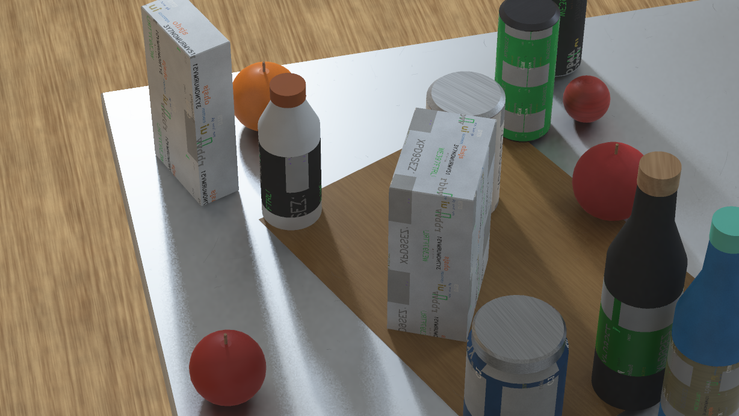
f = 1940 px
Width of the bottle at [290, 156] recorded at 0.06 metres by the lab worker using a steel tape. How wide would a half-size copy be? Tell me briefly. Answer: That comes to 0.03 metres.
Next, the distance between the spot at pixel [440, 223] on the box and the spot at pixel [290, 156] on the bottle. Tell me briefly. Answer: 0.21 metres
